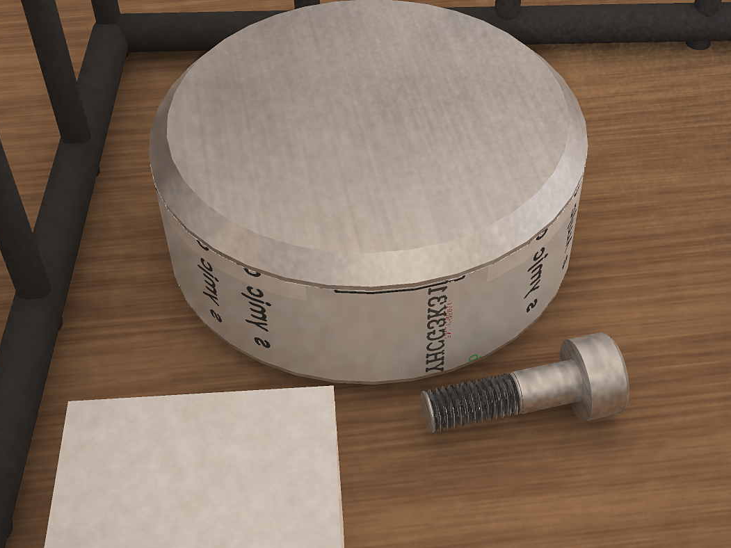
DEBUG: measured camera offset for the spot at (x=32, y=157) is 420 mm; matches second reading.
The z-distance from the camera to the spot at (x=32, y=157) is 420 mm.
